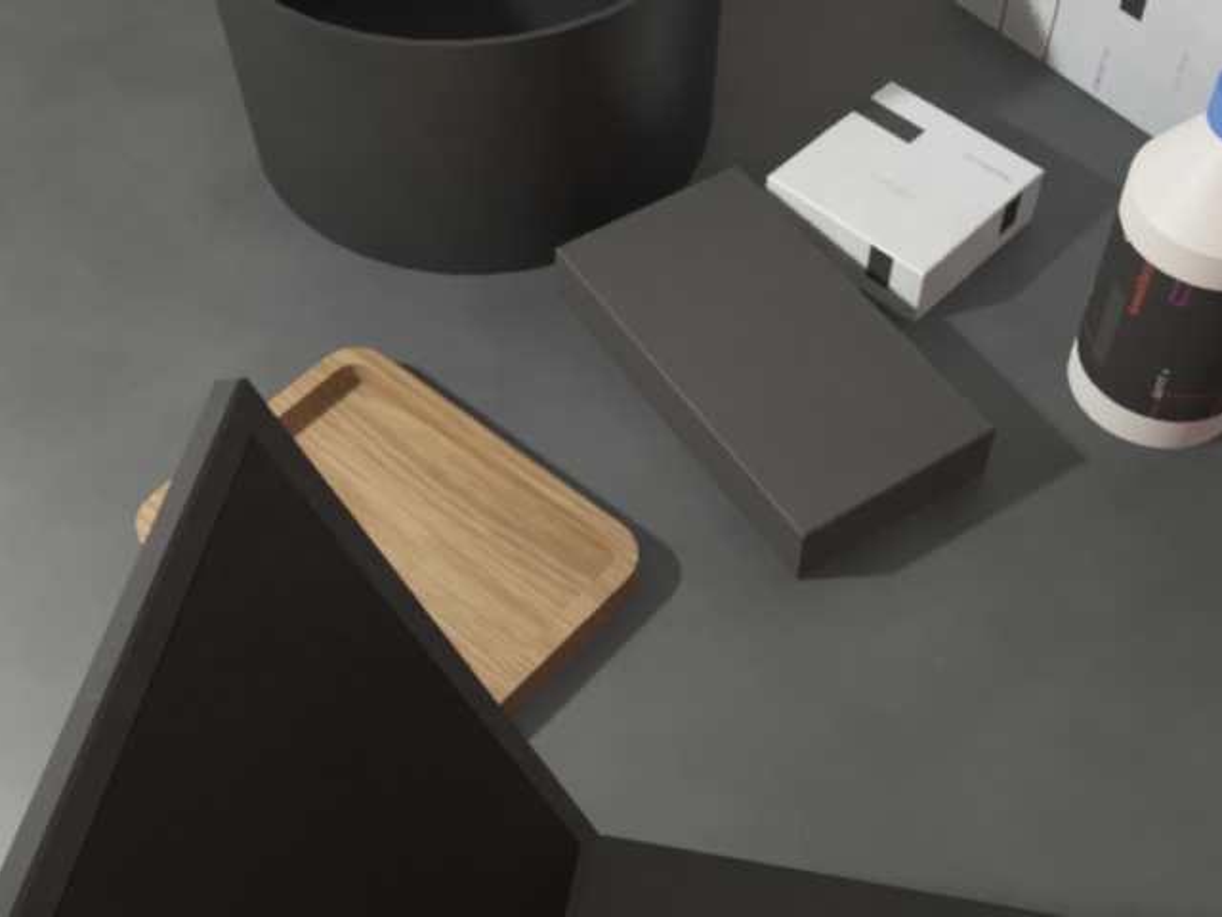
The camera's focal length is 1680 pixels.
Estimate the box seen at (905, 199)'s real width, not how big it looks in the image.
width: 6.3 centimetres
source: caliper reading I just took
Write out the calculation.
Real span ~ 6.3 cm (from the question)
There's nothing to calculate: the width is 6.3 cm.
